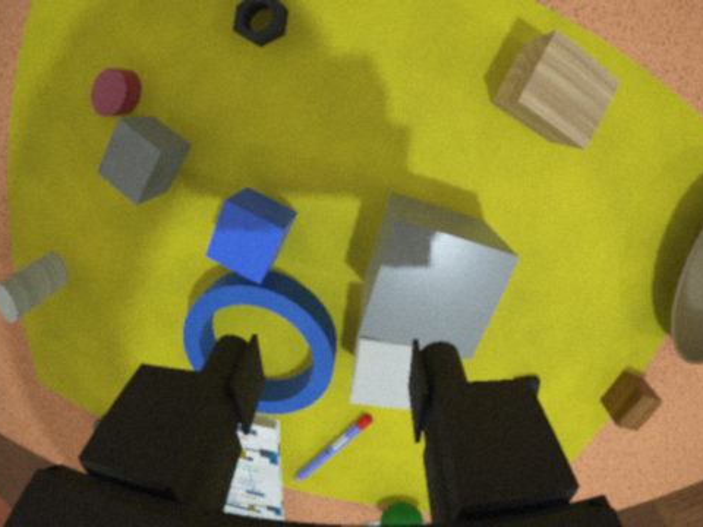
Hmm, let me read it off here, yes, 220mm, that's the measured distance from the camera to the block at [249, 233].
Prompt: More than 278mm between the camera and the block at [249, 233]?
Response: no

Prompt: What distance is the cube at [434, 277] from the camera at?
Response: It's 191mm away.

